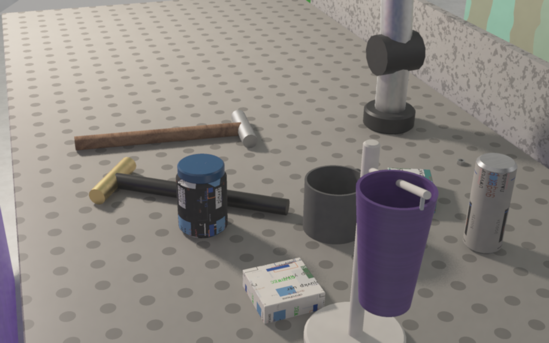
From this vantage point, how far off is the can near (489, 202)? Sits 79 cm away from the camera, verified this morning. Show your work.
Distance = 79.0 cm (given)
No estimate is needed, so the answer is 79.0 cm.
